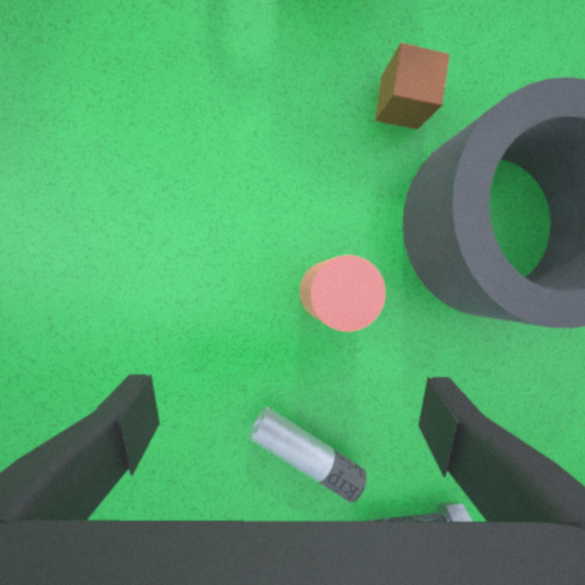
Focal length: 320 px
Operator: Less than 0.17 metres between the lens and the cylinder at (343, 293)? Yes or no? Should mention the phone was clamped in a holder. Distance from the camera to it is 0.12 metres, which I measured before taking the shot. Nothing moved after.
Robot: yes
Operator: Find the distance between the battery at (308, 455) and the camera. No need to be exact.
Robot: 0.14 metres
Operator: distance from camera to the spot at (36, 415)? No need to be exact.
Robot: 0.14 metres
